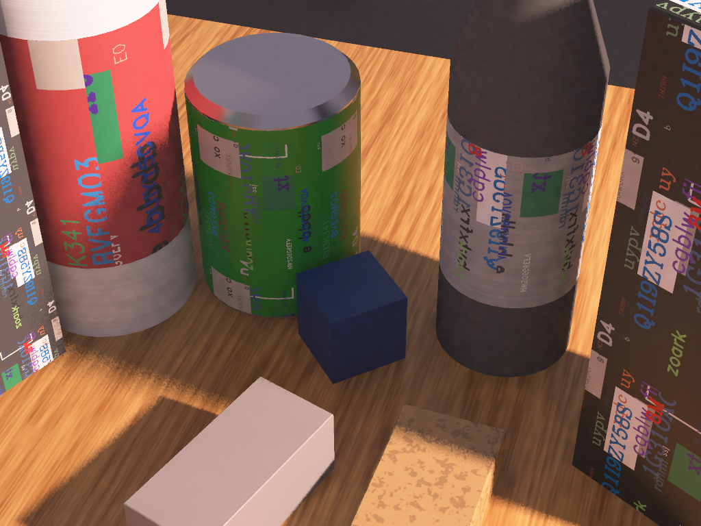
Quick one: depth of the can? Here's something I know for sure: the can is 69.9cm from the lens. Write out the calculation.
Distance = 69.9 cm (given)
There's nothing to calculate: the depth is 69.9 cm.
